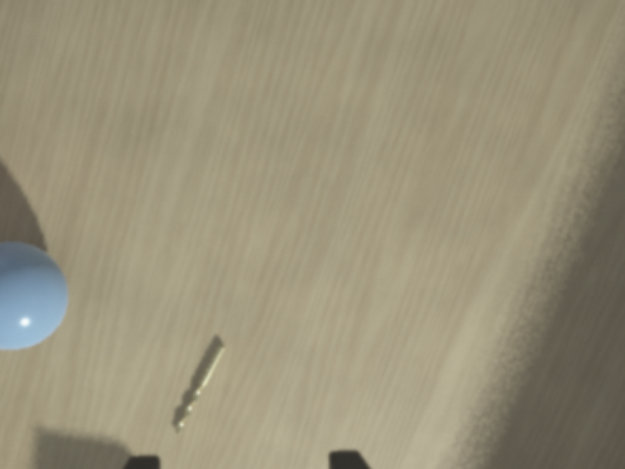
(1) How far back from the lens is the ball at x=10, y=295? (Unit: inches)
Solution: 12 in
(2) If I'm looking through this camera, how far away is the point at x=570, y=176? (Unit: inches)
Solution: 16 in
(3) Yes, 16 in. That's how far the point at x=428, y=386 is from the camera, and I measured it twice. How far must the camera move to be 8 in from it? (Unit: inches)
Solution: 8 in
